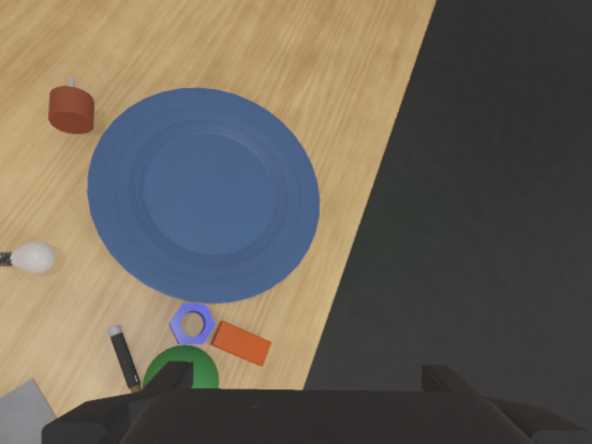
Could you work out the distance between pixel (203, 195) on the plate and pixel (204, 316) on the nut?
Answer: 13.6 centimeters
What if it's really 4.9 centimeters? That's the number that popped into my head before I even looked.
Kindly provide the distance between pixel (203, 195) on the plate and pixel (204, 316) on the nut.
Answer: 13.6 centimeters
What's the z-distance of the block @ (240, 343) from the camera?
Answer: 38.6 centimeters
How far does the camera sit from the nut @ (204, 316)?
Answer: 37.6 centimeters
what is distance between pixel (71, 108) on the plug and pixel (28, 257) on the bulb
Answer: 14.7 centimeters
